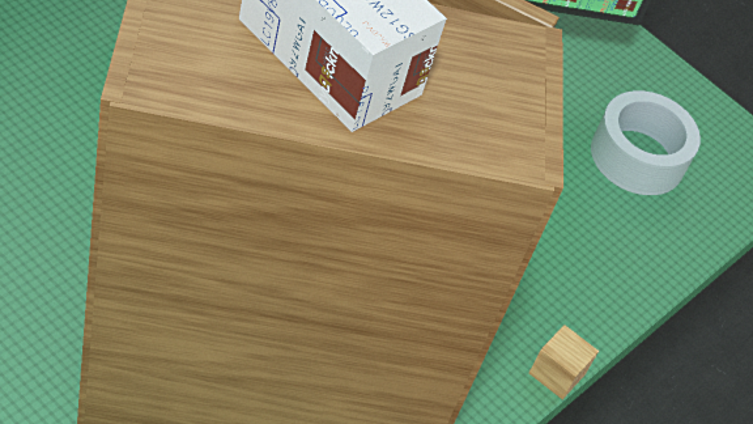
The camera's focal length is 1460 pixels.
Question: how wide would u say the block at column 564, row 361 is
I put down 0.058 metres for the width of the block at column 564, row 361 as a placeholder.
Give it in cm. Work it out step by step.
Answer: Depth ≈ 133.6 cm
Edge pixels: (543, 346), (582, 377)
Span in pixels = √((582 − 543)² + (377 − 346)²) = 50 px
Actual span = depth × span in pixels / focal length = 133.6 × 50 / 1460 = 4.6 cm
